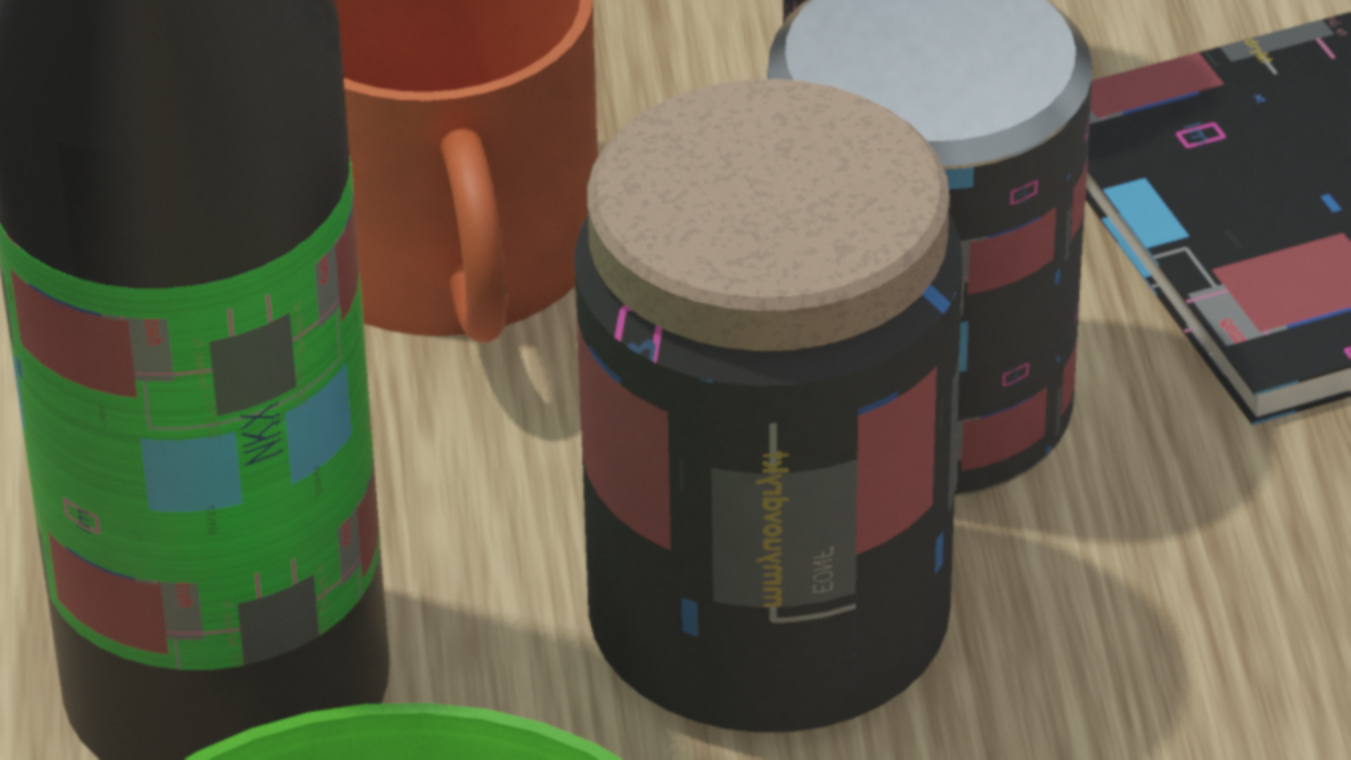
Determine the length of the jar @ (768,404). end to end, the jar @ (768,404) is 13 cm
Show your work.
Real size = 13.0 cm (your figure)
So the length is 13.0 cm.
